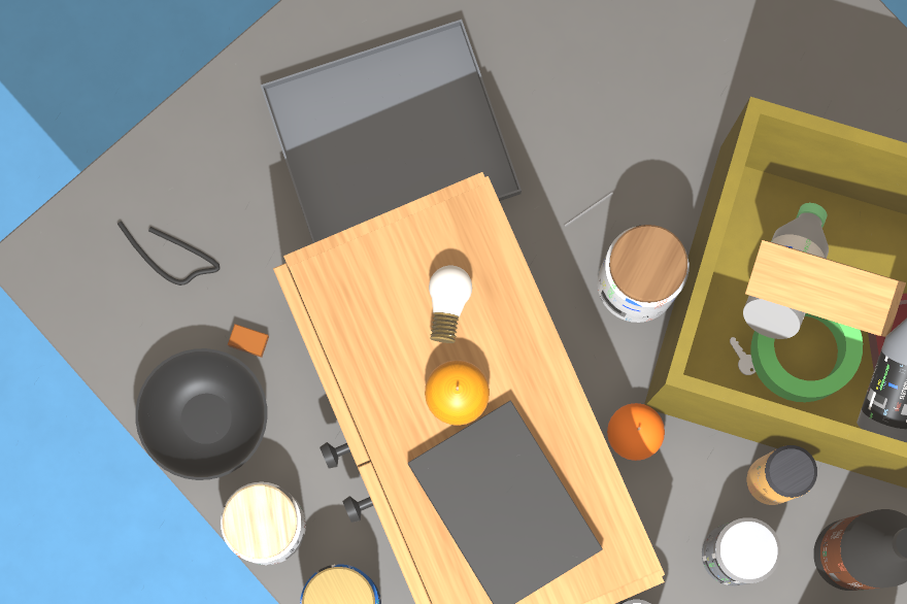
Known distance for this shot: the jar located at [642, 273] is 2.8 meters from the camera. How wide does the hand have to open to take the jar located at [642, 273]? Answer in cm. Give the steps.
Depth = 280.0 cm (as stated)
Edge pixels: (606, 255), (679, 291)
Size in the image = sqrt((679 - 606)^2 + (291 - 255)^2) = 81 px
Focal length: about 2120 px
Physical size = depth * size in the image / focal length = 280.0 * 81 / 2120 = 10.7 cm
